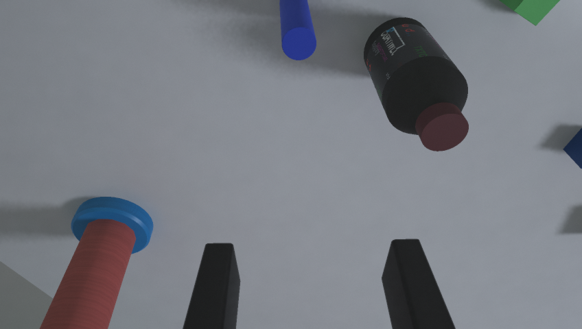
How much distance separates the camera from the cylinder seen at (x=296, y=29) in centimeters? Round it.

around 24 centimetres

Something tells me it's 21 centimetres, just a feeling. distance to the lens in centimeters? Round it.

around 24 centimetres

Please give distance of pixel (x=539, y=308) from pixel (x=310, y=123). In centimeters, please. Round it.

around 58 centimetres

